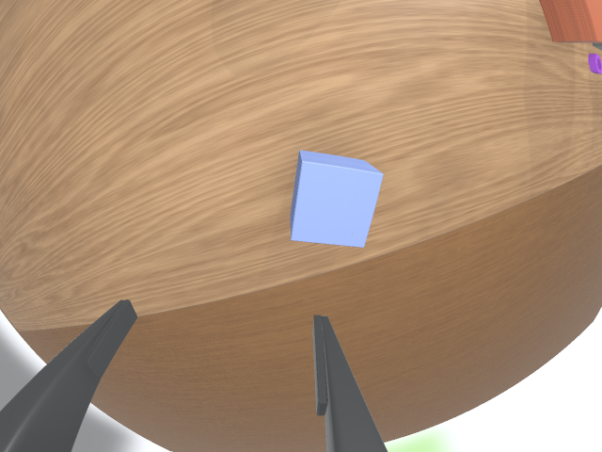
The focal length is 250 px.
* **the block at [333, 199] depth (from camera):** 11 cm.
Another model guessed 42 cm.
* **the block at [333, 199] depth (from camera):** 11 cm.
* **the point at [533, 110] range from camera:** 12 cm.
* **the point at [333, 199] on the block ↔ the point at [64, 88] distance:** 19 cm.
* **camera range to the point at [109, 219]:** 14 cm.
